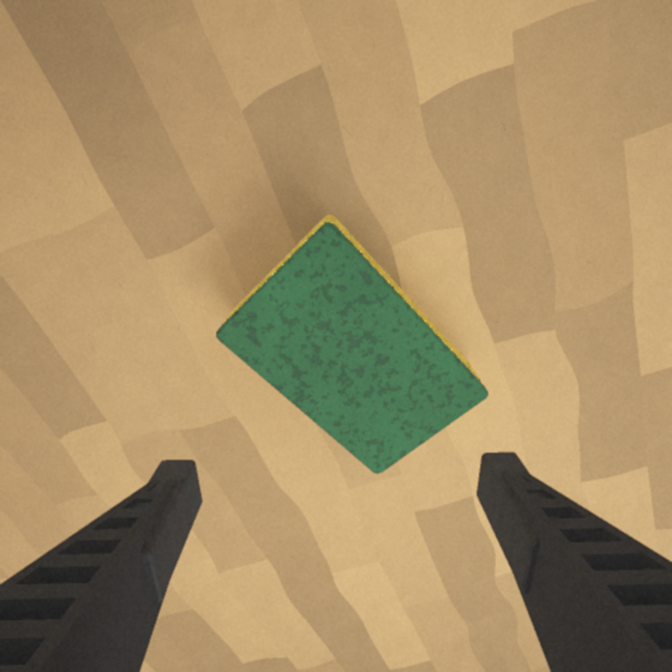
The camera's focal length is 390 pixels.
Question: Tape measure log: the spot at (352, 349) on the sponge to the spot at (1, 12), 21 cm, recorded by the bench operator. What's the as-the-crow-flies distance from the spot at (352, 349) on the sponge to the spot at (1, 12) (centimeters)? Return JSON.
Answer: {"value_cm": 21}

